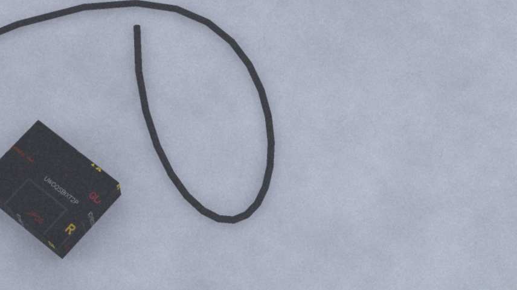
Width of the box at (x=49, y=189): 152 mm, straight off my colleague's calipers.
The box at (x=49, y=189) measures 152 mm across.
